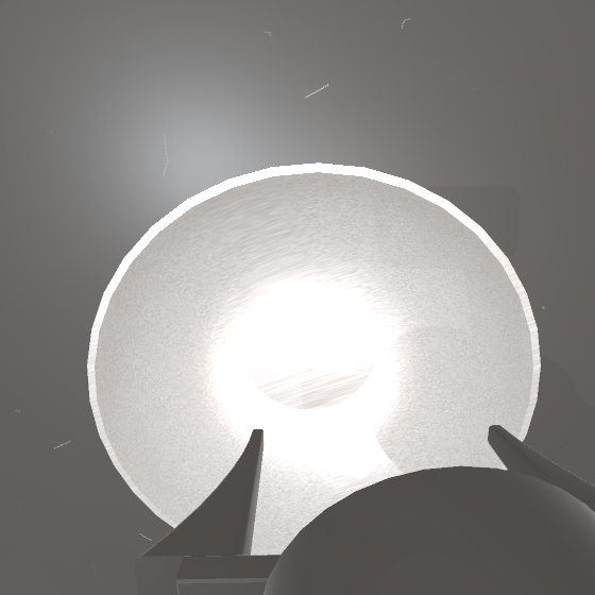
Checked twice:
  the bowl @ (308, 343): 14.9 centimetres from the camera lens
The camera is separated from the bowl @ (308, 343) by 14.9 centimetres.
